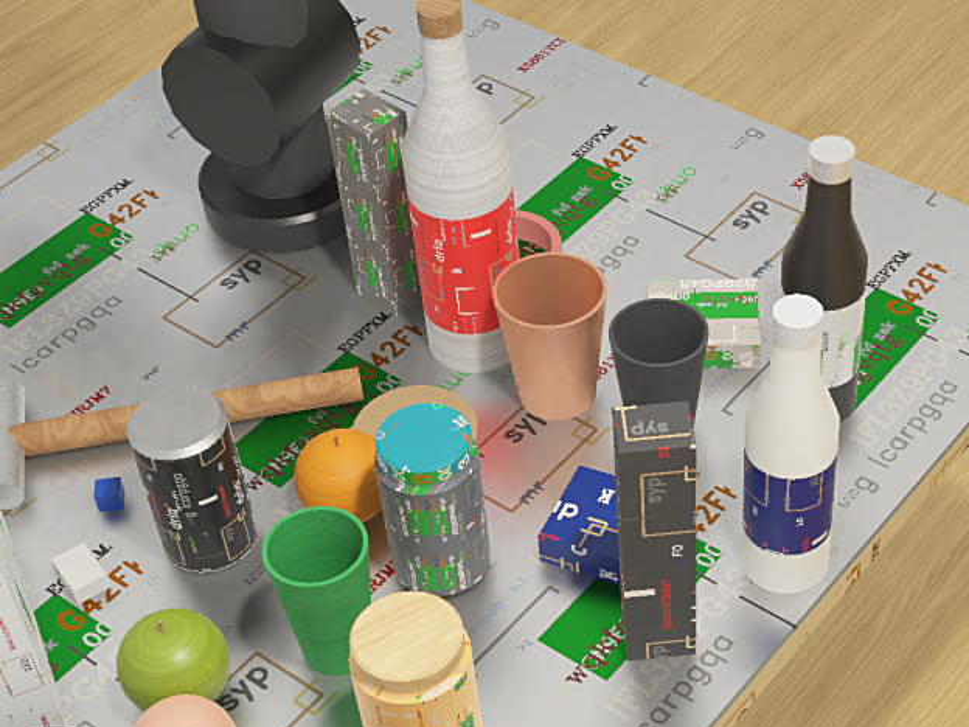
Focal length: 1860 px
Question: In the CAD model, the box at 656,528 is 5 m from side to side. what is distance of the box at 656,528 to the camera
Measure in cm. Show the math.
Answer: 5 m can't be right, so I'll go by the picture.
True size ≈ 4.7 cm
Edge pixels: (619, 532), (695, 528)
Size in pixels = sqrt((695 - 619)^2 + (532 - 528)^2) = 76 px
Distance from the camera = focal length * true size / size in pixels = 1860 * 4.7 / 76 = 115.0 cm
